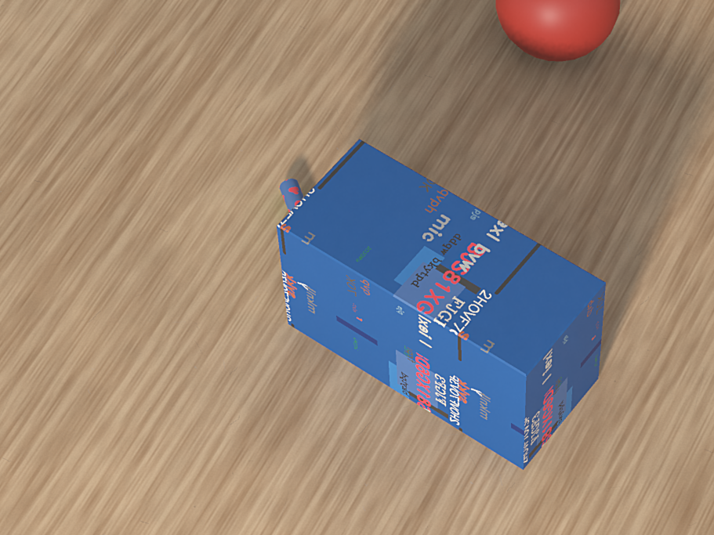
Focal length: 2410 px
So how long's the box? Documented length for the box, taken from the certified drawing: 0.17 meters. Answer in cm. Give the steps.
Actual span ≈ 17.0 cm (given)
There's nothing to calculate: the length is 17.0 cm.
